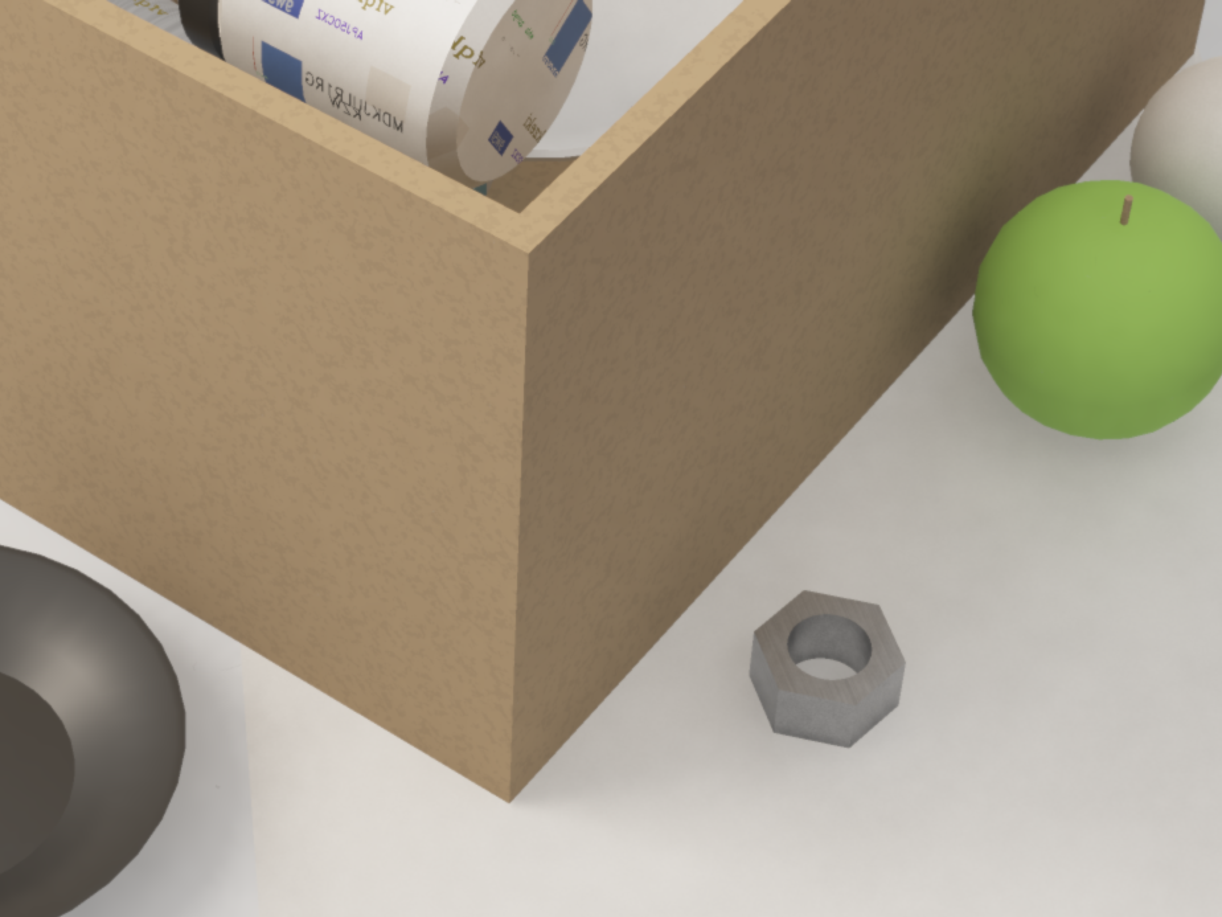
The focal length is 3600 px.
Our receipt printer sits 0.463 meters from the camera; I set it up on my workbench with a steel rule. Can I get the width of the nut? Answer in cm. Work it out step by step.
Distance: about 103.7 cm
Edges: (751, 653), (901, 684)
Apparent size = sqrt((901 - 751)^2 + (684 - 653)^2) = 153 px
Physical size = distance * apparent size / focal length = 103.7 * 153 / 3600 = 4.4 cm
